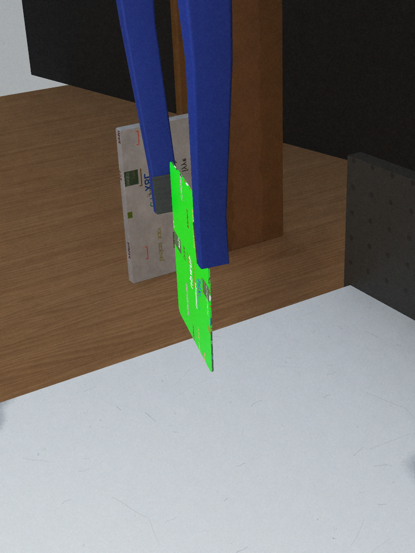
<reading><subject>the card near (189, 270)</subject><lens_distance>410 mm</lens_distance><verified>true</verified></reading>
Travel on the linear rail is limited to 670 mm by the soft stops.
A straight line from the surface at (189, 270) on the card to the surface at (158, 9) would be 4130 mm long.
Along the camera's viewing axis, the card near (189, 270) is 410 mm out.
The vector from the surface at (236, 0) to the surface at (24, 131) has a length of 1992 mm.
